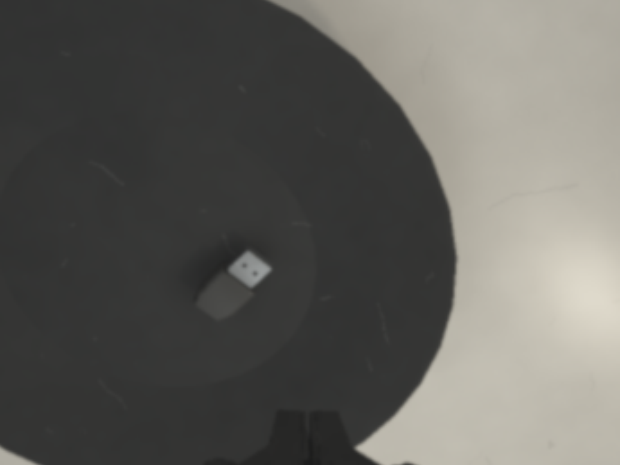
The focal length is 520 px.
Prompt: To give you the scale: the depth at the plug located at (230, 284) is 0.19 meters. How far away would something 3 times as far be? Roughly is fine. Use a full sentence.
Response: That would be 0.57 meters.

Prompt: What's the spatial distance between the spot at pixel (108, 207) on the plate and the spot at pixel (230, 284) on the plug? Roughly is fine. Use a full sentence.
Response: A straight line from the spot at pixel (108, 207) on the plate to the spot at pixel (230, 284) on the plug would be 0.05 meters long.

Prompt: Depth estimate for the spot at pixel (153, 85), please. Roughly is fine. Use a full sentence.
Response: Along the camera's viewing axis, the spot at pixel (153, 85) is 0.16 meters out.

